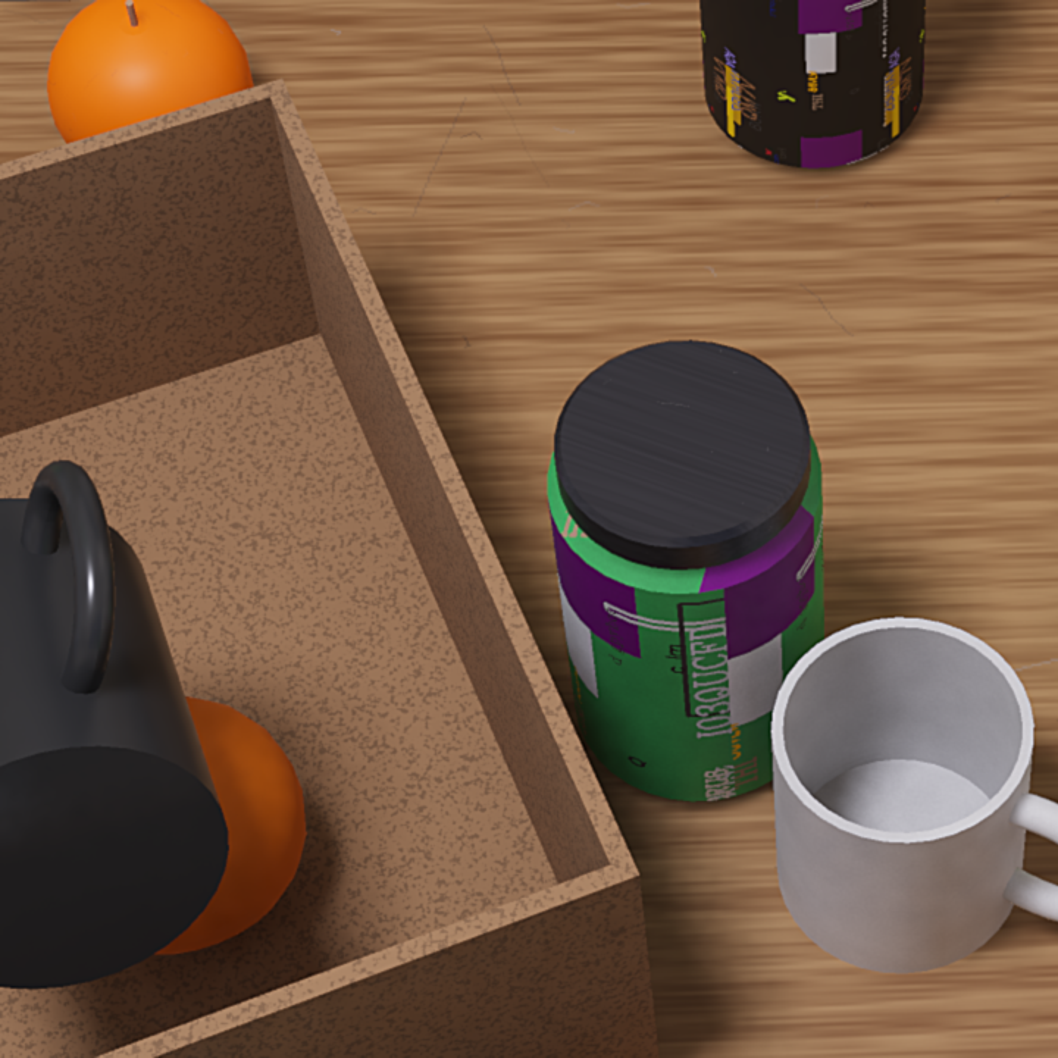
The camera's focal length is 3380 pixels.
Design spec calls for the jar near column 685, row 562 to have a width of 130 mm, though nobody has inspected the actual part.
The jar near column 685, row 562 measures 74 mm across.
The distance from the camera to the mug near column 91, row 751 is 840 mm.
